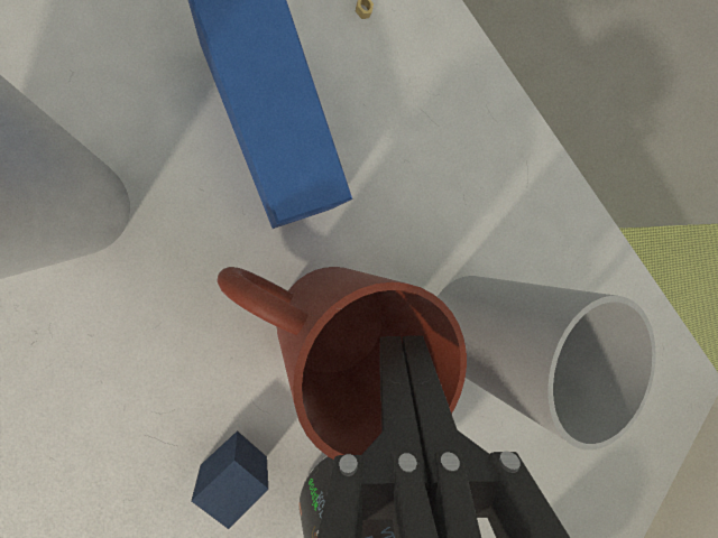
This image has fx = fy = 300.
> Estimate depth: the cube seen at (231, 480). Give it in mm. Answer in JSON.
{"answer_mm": 157}
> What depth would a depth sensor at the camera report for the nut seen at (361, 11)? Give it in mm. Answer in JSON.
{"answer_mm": 183}
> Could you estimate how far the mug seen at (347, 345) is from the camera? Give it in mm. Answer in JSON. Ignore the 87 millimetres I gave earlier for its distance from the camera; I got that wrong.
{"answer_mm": 197}
